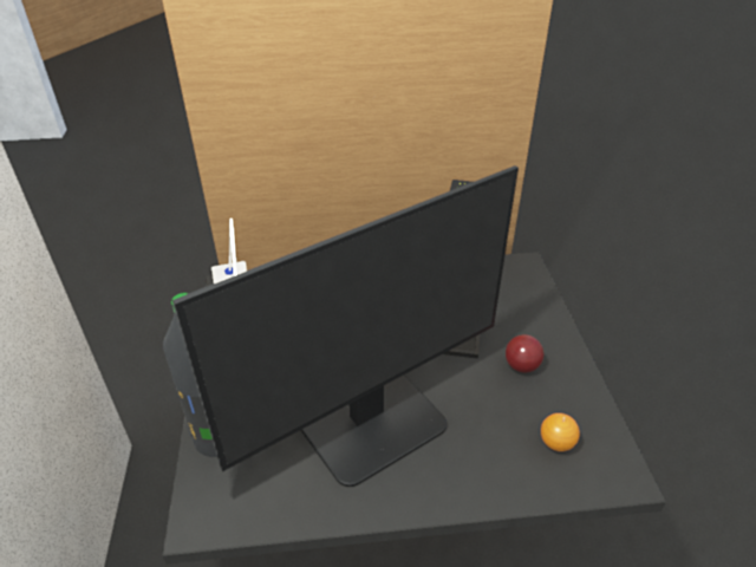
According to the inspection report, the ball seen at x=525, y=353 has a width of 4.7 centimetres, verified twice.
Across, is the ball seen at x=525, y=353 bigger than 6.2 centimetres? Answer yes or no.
no
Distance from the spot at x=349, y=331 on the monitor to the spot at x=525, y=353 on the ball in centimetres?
28 centimetres
